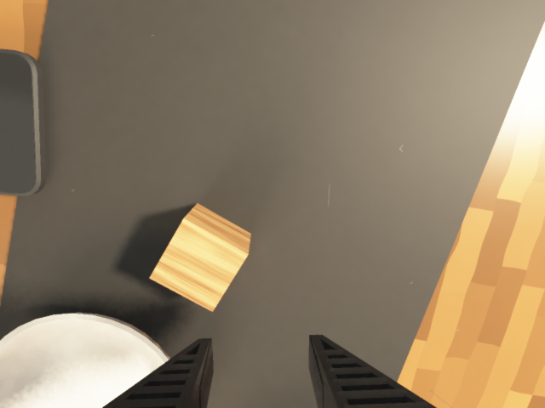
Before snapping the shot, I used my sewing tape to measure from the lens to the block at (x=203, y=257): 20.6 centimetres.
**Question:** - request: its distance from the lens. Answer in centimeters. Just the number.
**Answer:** 20.6

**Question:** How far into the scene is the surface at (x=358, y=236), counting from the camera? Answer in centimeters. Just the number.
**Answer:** 24.9

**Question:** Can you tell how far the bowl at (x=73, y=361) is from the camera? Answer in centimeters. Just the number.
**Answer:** 25.9

